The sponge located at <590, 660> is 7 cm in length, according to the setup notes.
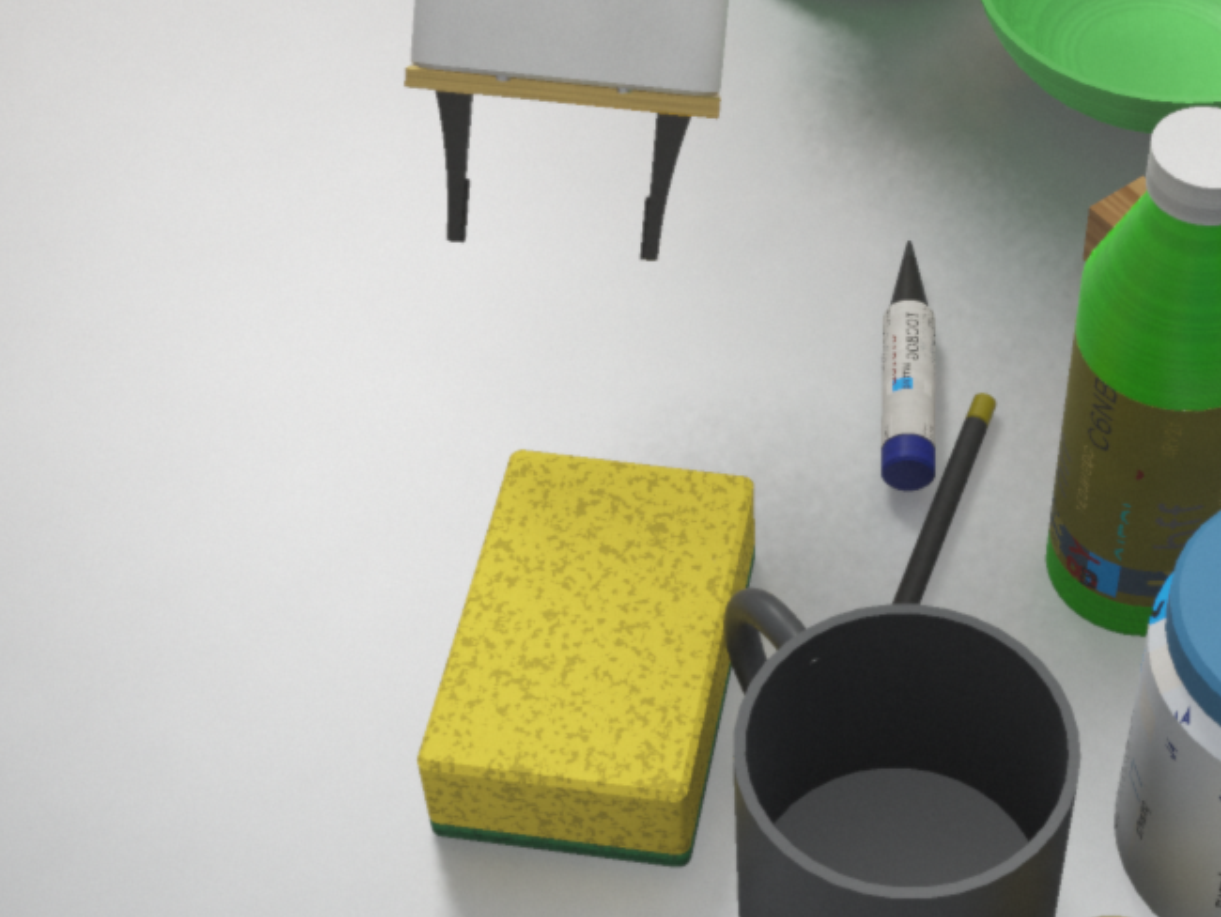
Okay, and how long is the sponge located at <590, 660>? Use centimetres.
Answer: I'll go with the given 7 cm.
